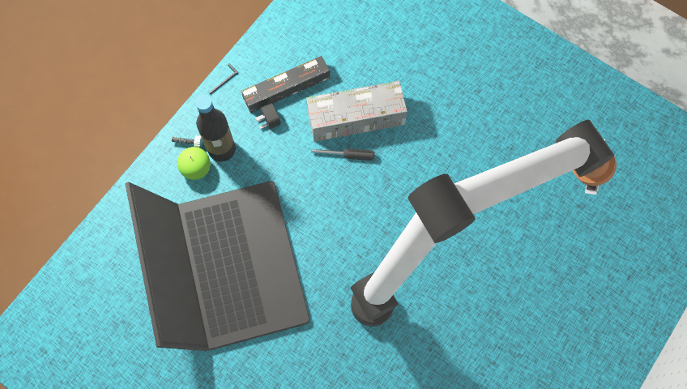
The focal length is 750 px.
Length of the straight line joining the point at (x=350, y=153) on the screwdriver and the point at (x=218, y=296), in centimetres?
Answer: I get 40 centimetres.
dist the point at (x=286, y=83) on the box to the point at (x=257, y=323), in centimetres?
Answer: My estimate is 51 centimetres.
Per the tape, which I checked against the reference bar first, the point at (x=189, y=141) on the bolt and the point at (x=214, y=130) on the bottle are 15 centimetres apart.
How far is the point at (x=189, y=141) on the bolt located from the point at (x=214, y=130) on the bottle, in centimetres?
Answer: 15 centimetres
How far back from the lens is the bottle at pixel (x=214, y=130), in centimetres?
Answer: The depth is 138 centimetres.
